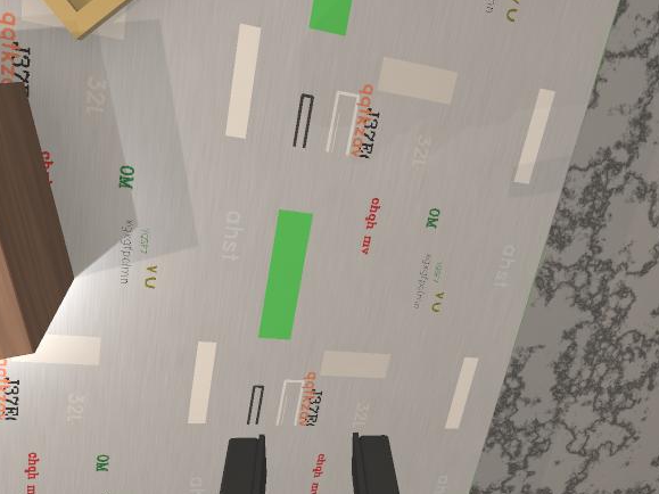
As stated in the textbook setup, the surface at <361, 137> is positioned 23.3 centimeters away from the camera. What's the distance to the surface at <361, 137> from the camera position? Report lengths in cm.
23.3 centimeters
